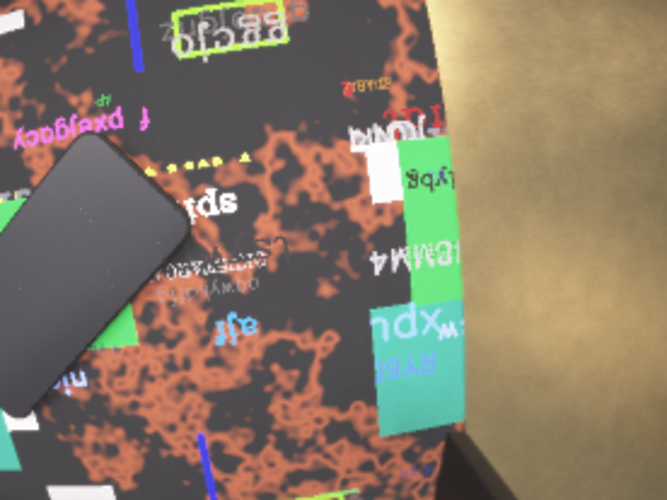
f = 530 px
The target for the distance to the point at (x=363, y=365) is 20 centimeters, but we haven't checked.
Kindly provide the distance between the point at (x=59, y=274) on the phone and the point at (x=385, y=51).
18.3 centimeters.

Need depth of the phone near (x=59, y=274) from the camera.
22.2 centimeters.

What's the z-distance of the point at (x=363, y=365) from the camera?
25.8 centimeters.

